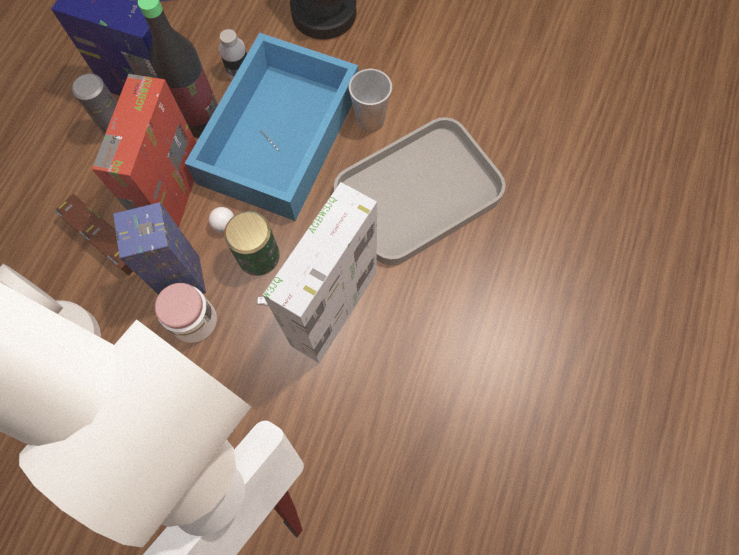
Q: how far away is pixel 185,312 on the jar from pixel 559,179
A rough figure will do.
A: About 0.7 meters.
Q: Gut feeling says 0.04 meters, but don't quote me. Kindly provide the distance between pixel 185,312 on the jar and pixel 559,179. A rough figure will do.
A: About 0.7 meters.
